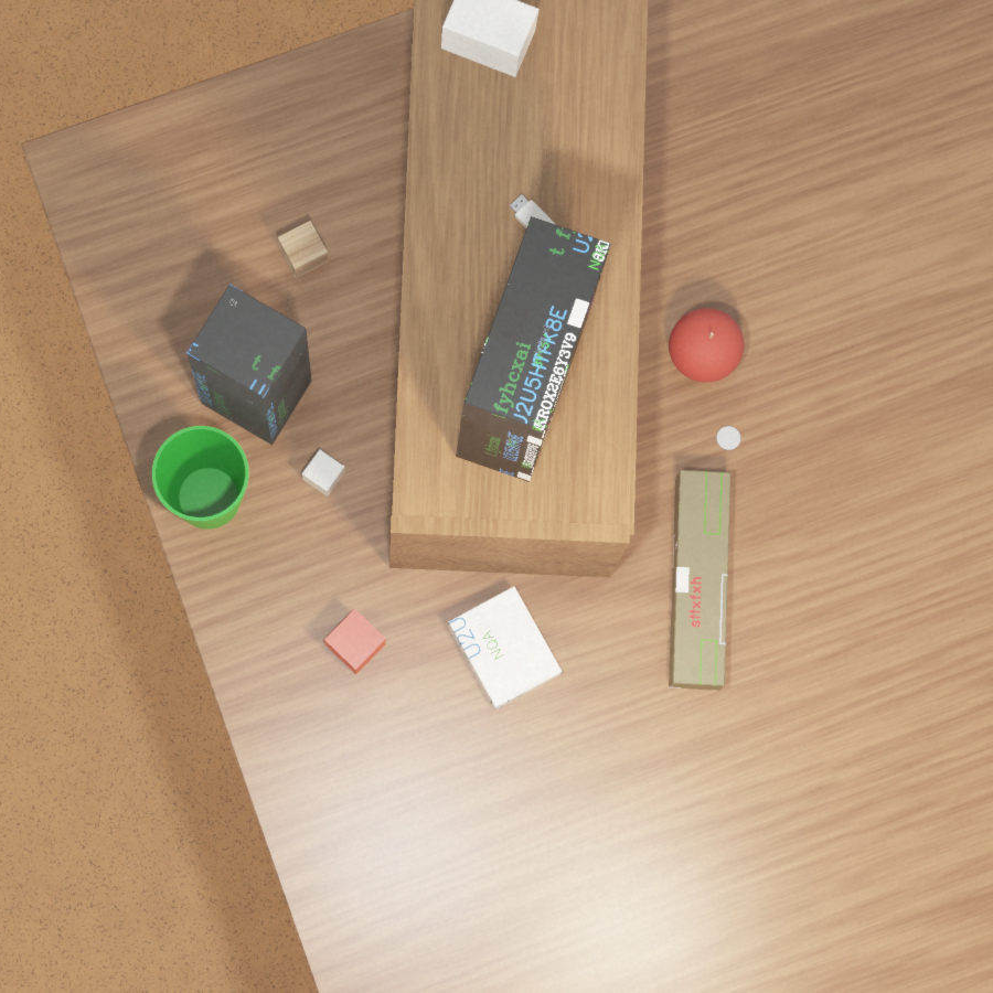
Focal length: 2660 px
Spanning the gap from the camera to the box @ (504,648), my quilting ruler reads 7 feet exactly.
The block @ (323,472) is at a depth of 7 feet.
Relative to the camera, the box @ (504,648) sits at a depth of 7 feet.
